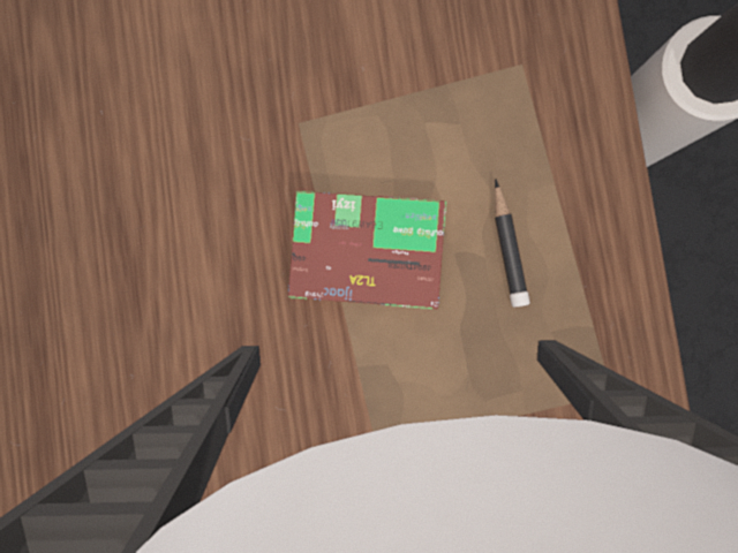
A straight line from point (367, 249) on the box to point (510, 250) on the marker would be 121 mm long.
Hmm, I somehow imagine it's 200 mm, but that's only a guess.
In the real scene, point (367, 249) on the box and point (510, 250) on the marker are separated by 121 mm, point to point.
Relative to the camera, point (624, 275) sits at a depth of 430 mm.
